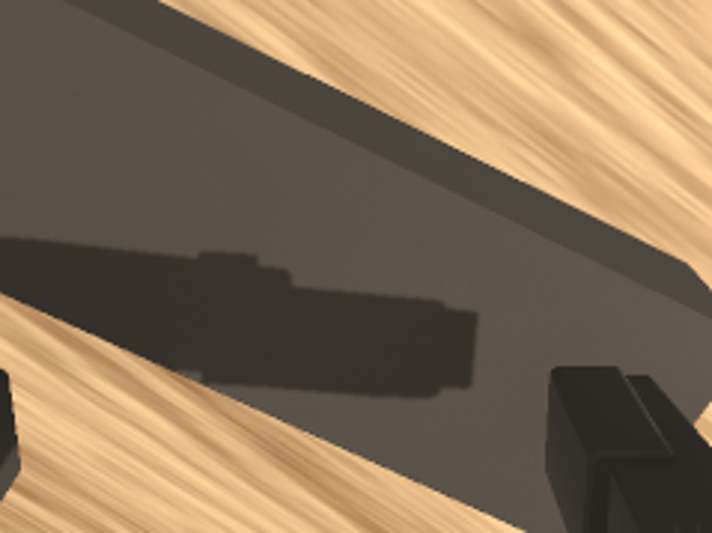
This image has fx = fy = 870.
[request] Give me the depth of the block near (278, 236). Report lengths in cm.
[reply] Roughly 11.4 centimetres.
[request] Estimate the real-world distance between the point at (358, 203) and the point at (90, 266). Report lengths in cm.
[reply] Roughly 3.7 centimetres.
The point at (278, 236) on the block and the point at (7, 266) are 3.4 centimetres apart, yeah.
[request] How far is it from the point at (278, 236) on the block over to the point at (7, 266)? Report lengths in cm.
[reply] 3.4 centimetres.
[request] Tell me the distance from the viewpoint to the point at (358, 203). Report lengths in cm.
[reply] Roughly 10.3 centimetres.
